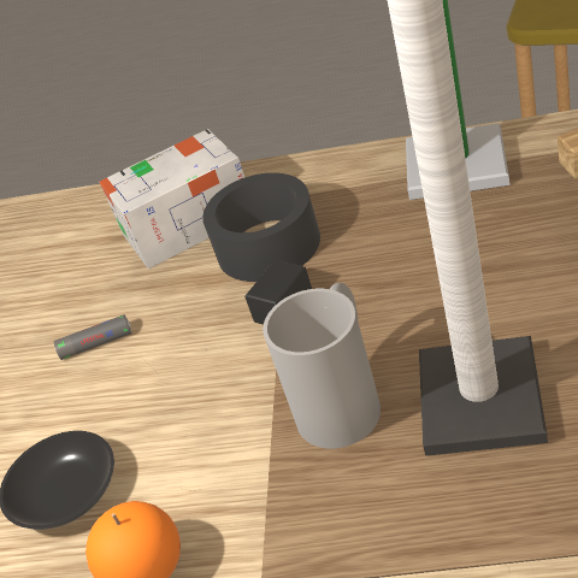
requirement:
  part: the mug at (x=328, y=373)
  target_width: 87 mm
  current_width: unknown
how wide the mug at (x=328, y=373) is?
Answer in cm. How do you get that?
Distance ~ 69.1 cm
Opposite edges: (279, 379), (367, 358)
Apparent size = sqrt((367 - 279)**2 + (379 - 358)**2) = 90 px
Focal length ~ 980 px
True size = distance * apparent size / focal length = 69.1 * 90 / 980 = 6.3 cm
